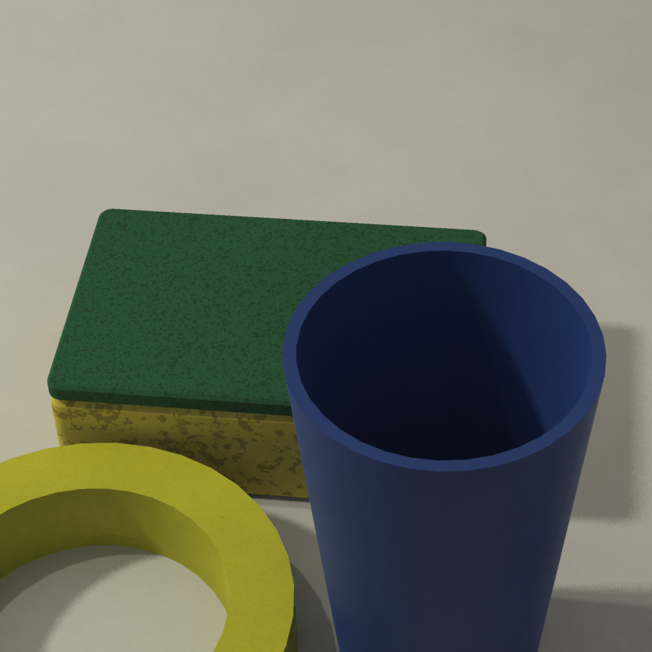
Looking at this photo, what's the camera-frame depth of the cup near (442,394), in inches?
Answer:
17.8 inches
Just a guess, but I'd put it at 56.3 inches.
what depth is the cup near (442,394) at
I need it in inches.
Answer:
17.8 inches
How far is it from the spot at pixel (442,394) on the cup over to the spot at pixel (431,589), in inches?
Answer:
2.3 inches
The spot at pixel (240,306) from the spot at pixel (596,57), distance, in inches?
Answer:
8.2 inches
